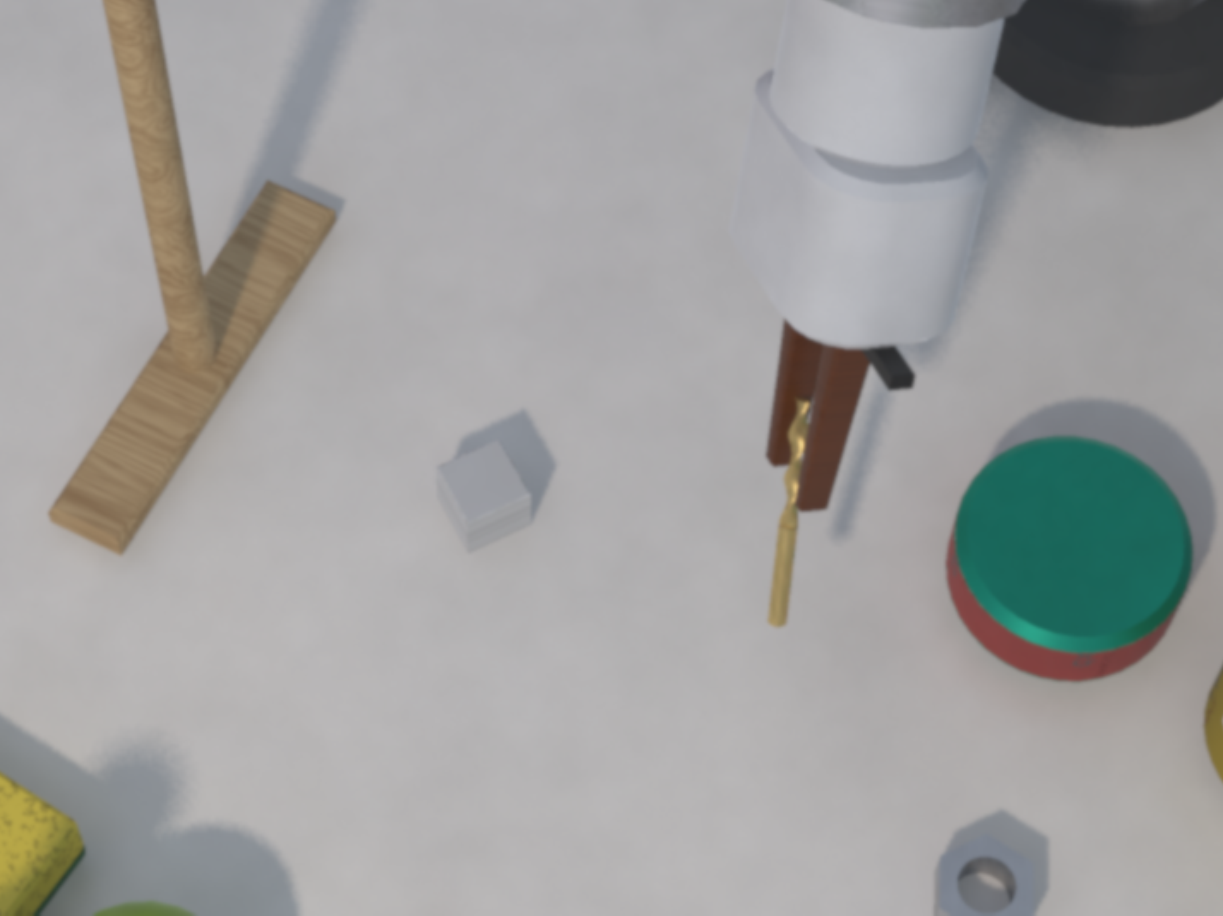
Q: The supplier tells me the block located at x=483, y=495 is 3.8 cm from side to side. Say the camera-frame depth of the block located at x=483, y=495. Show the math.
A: Real span = 3.8 cm (as stated)
Edge pixels: (446, 512), (521, 478)
Apparent span = √((521 − 446)² + (512 − 478)²) = 82 px
Focal length ≈ 3150 px
Distance = focal length × real span / apparent span = 3150 × 3.8 / 82 = 146.0 cm
